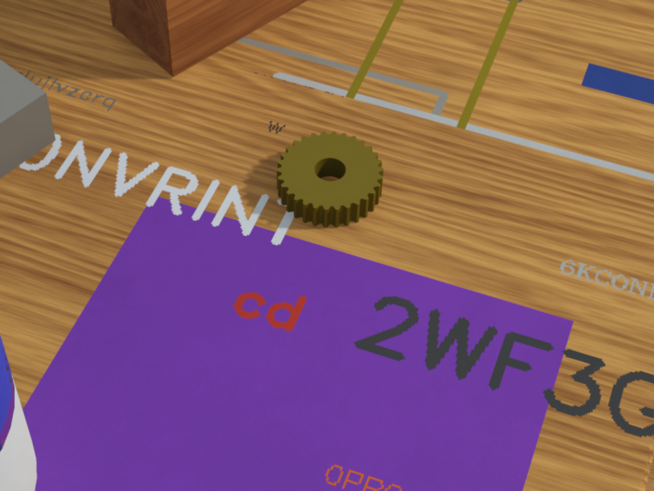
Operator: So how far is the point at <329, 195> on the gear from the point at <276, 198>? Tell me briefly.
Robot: From the point at <329, 195> on the gear to the point at <276, 198> it is 2.2 centimeters.
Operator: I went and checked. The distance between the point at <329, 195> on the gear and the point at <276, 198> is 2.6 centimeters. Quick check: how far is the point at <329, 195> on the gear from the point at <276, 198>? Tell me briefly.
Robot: The point at <329, 195> on the gear and the point at <276, 198> are 2.6 centimeters apart.
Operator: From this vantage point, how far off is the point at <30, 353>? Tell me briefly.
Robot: The distance between the lens and the point at <30, 353> is 48.1 centimeters.
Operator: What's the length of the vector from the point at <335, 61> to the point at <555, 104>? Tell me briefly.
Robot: Straight-line distance, the point at <335, 61> to the point at <555, 104>: 10.2 centimeters.
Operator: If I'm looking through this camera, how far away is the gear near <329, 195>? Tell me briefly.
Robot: The distance between the lens and the gear near <329, 195> is 51.9 centimeters.
